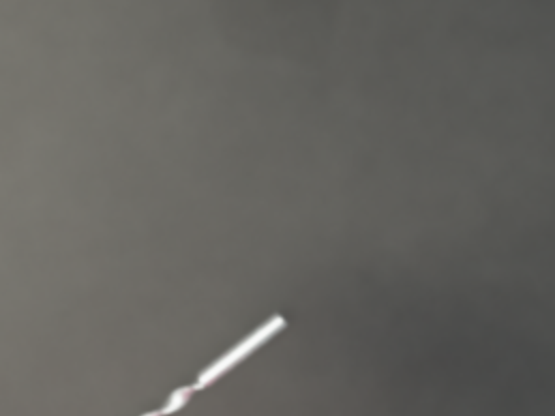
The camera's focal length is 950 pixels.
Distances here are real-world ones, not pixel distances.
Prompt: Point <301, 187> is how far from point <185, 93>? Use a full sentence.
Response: Taking depth into account, point <185, 93> and point <301, 187> are 4.2 cm apart.

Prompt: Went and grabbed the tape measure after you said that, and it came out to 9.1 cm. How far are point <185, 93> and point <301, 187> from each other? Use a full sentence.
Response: Going straight from point <185, 93> to point <301, 187> covers 9.1 cm.

